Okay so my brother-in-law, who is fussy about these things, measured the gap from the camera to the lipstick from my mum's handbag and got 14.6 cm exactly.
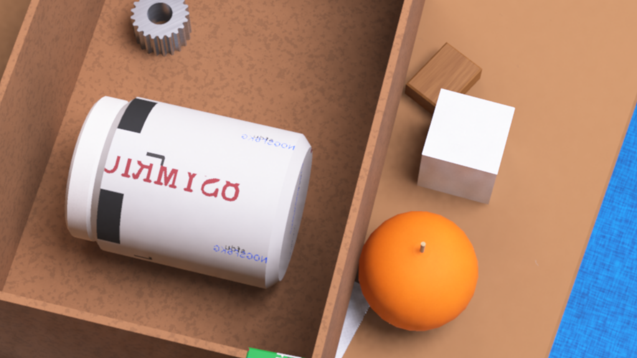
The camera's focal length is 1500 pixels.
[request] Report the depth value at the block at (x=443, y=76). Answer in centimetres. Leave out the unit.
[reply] 91.2
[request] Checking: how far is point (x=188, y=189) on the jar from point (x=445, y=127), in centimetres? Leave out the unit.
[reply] 16.2
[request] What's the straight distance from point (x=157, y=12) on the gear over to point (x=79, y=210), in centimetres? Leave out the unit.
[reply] 16.8
